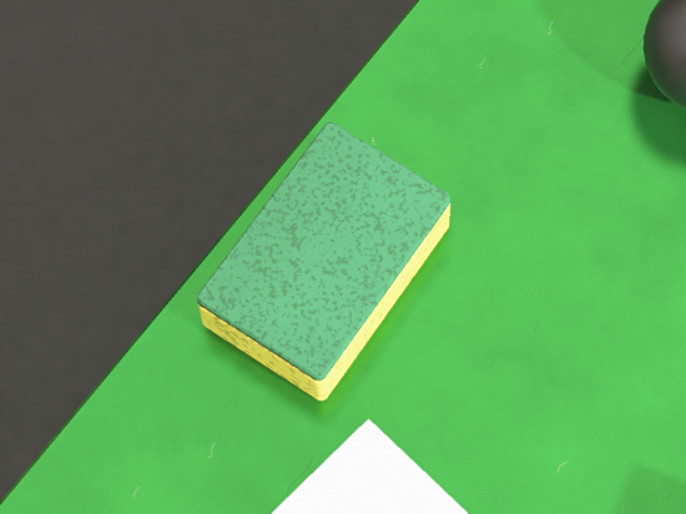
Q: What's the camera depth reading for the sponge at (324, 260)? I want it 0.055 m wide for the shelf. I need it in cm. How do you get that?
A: Real span ~ 7.5 cm
Endpoints: (259, 212), (391, 306)
Span in the image = sqrt((391 - 259)**2 + (306 - 212)**2) = 162 px
Focal length ~ 2220 px
Depth = focal length * real span / span in the image = 2220 * 7.5 / 162 = 102.8 cm
